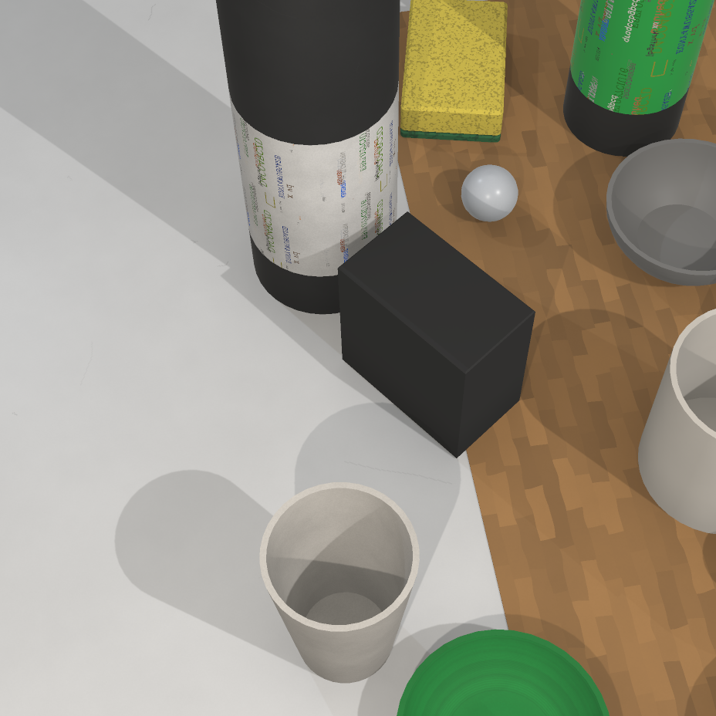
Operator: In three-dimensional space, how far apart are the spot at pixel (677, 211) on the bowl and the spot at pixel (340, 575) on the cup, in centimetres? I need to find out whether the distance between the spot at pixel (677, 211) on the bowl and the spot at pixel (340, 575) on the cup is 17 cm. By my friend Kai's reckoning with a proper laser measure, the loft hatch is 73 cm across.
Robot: 32.2
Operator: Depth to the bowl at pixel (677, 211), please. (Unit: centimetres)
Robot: 82
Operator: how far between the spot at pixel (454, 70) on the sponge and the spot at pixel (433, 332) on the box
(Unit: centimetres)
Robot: 25
